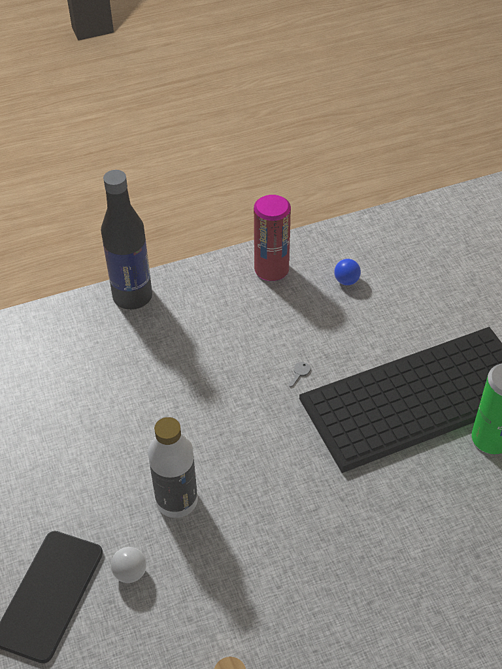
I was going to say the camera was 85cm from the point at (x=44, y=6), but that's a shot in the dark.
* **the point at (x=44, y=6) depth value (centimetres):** 367.8
